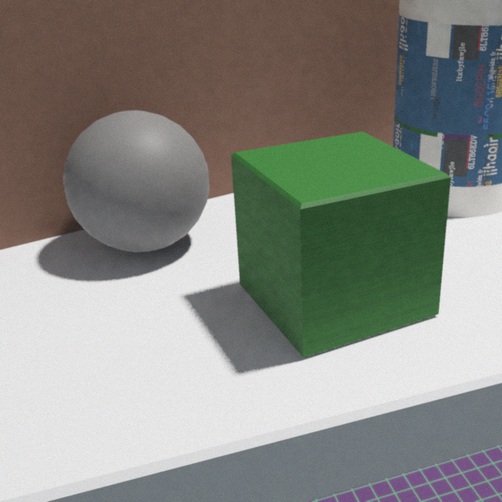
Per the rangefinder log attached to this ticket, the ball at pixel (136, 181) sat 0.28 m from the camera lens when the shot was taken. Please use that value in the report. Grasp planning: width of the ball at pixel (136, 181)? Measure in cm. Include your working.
Distance = 28.0 cm, as given
Opposite edges: (85, 130), (187, 232)
Size in pixels = √((187 - 85)² + (232 - 130)²) = 144 px
Focal length ≈ 670 px
Physical size = distance × size in pixels / focal length = 28.0 × 144 / 670 = 6.0 cm
